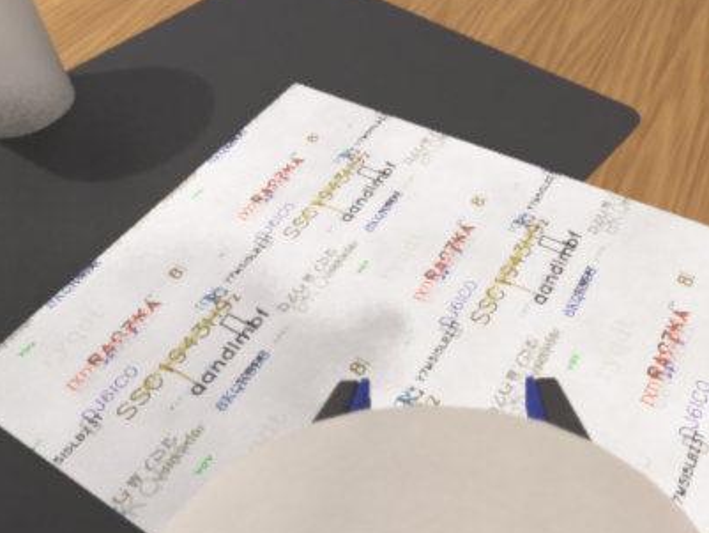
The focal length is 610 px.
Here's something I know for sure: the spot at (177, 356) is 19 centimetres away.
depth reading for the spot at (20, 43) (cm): 24.5
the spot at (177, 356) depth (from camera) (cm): 19
